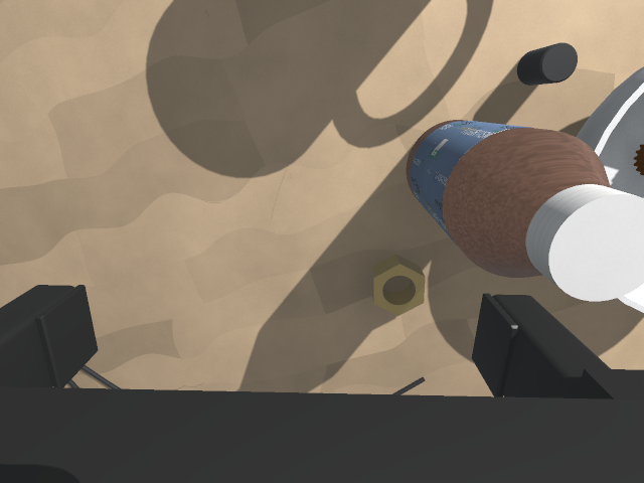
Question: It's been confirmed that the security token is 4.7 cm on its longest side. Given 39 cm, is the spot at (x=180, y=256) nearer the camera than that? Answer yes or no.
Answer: yes

